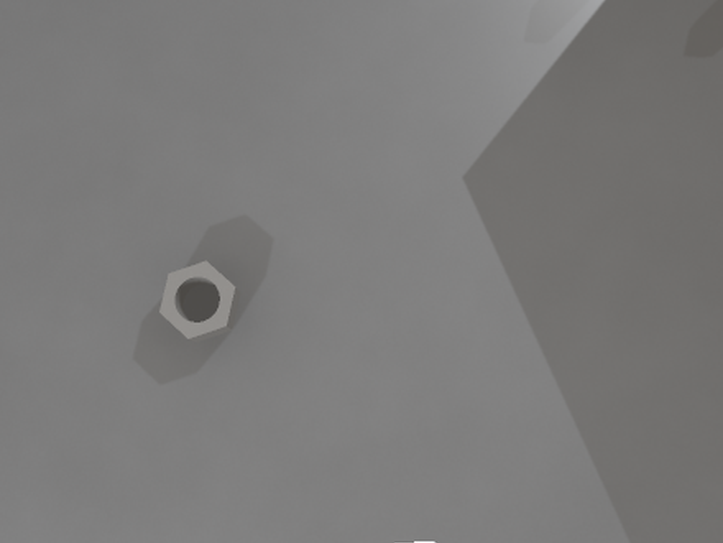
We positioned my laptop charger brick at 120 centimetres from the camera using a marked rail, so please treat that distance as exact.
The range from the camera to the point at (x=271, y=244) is 20.1 centimetres.
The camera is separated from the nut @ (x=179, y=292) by 19.1 centimetres.
